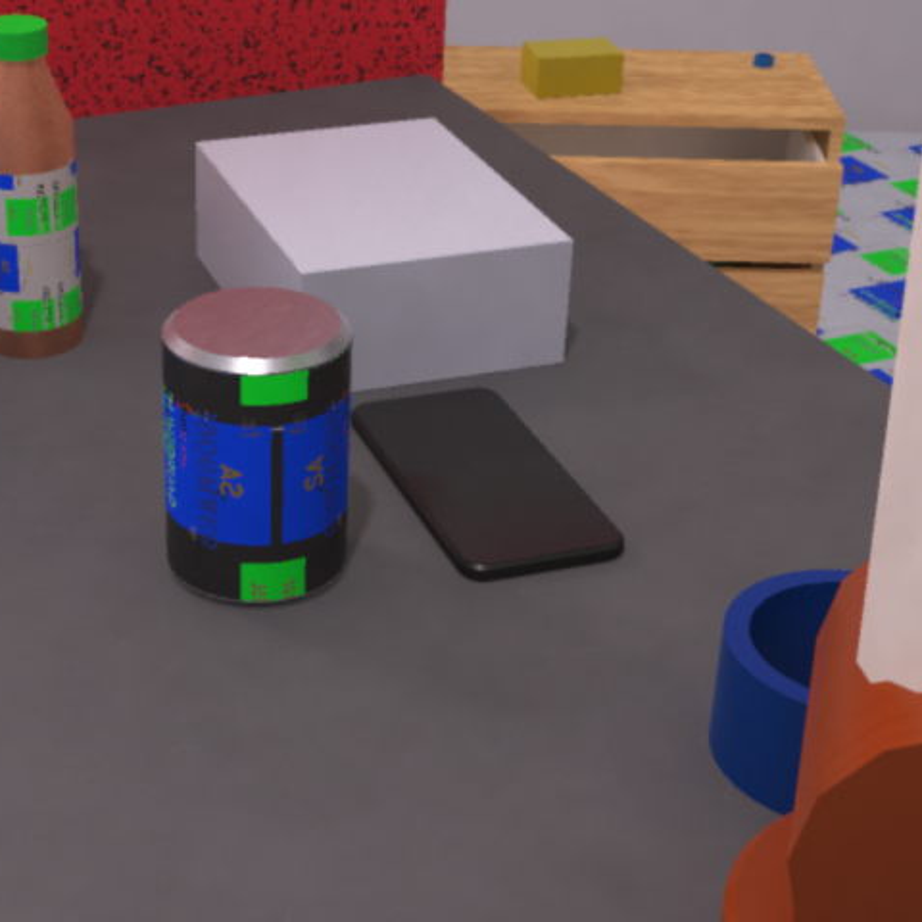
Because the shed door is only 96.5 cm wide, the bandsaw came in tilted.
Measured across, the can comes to 7.1 cm.
